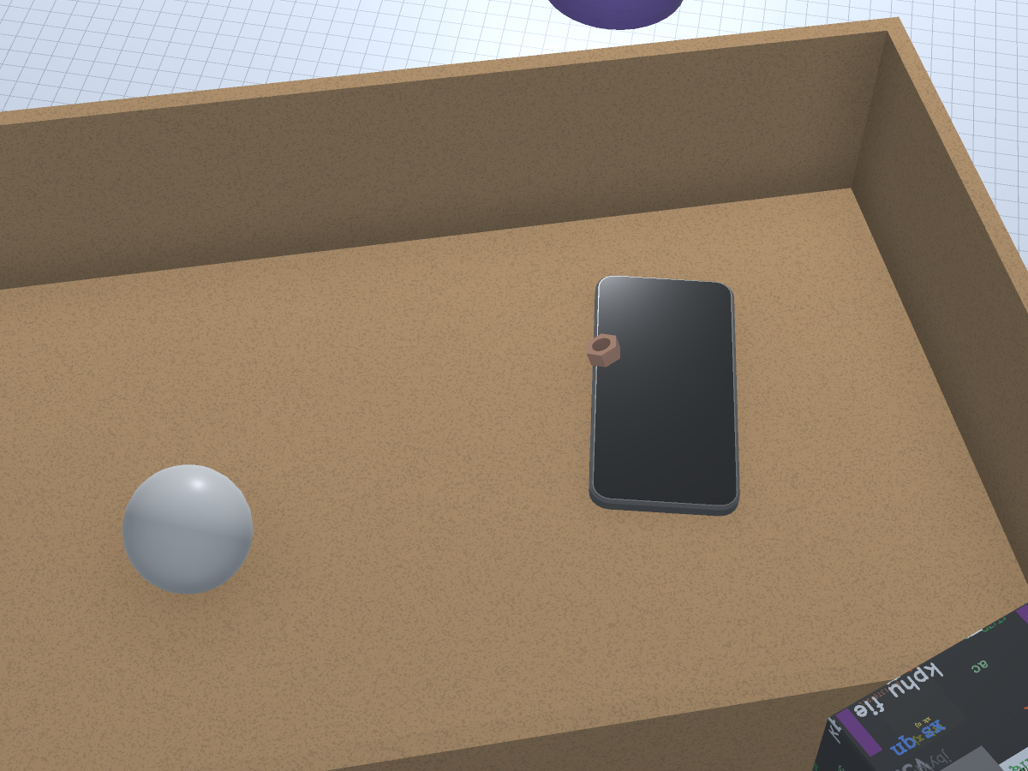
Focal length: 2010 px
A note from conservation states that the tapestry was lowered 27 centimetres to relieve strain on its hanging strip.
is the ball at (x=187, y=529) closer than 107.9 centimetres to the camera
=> Yes.
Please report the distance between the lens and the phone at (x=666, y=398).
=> It's about 104.7 centimetres away.
